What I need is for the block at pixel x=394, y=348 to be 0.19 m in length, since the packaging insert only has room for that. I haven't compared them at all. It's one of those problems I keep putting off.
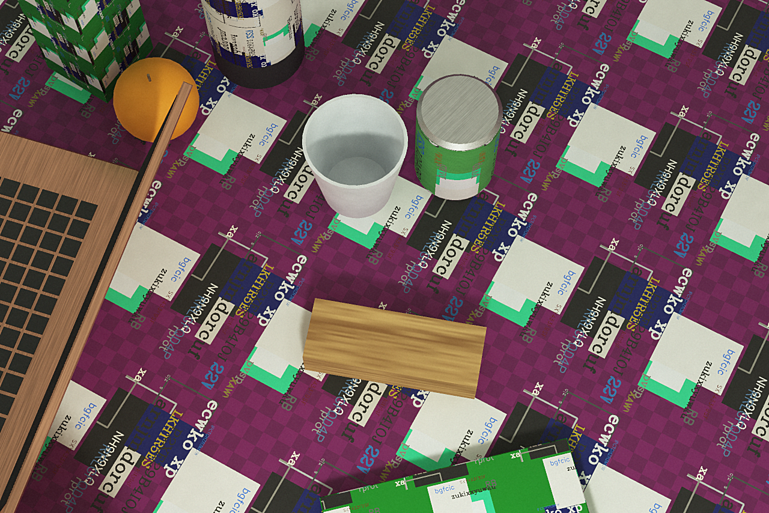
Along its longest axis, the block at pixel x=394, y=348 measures 0.149 m.
